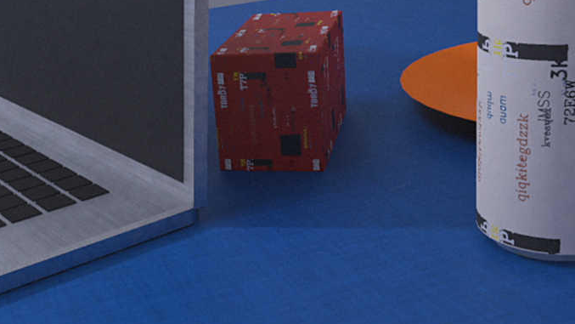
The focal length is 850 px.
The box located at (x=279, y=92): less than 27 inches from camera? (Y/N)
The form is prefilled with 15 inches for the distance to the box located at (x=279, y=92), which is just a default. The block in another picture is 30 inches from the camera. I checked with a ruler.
Y
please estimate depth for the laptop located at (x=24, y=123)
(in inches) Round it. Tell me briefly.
The distance from the camera to the laptop located at (x=24, y=123) is 22 inches.
